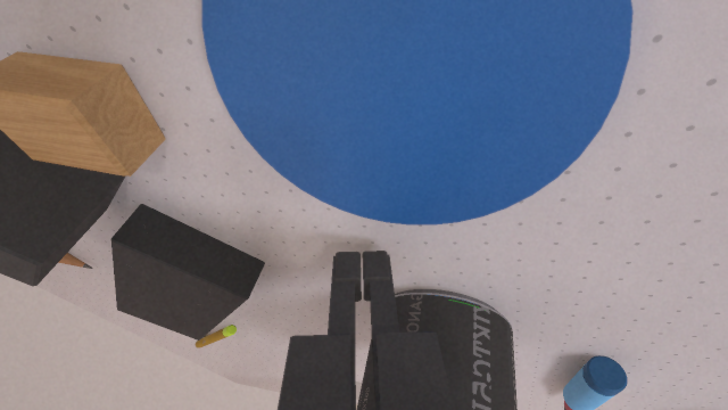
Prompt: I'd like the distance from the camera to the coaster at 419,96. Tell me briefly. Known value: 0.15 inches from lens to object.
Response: I think there's been a mix-up: it looks like 3.2 inches, not 0.15 inches.

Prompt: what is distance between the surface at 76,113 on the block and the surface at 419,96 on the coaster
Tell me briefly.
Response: Roughly 3.6 inches.

